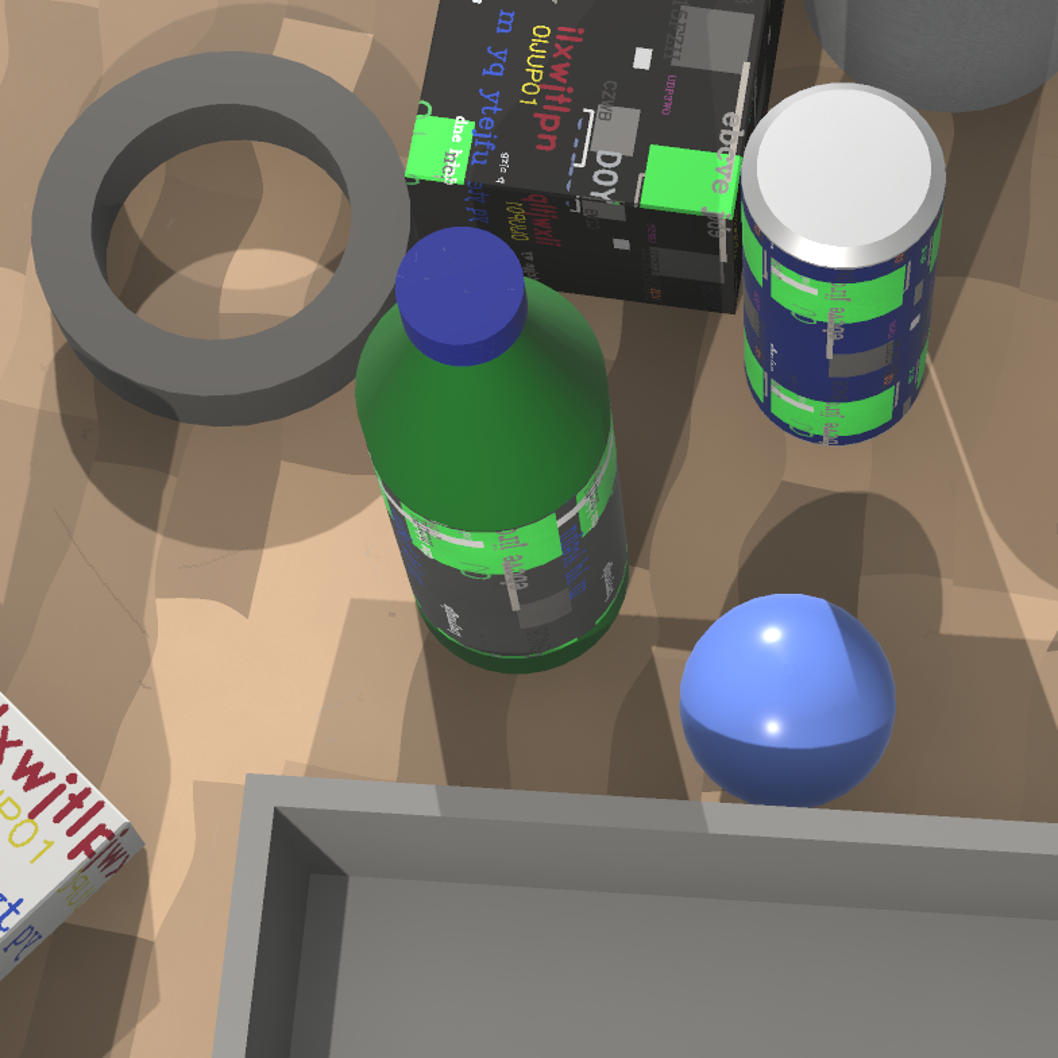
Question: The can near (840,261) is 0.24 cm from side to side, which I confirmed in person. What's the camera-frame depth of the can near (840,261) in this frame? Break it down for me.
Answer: 0.24 cm can't be right, so I'll go by the picture.
Physical size ≈ 5.1 cm
Opposite edges: (742, 264), (935, 264)
Size in the image = 935 − 742 = 193 px
Focal length ≈ 3350 px
Distance from the camera = focal length × physical size / size in the image = 3350 × 5.1 / 193 = 88.5 cm
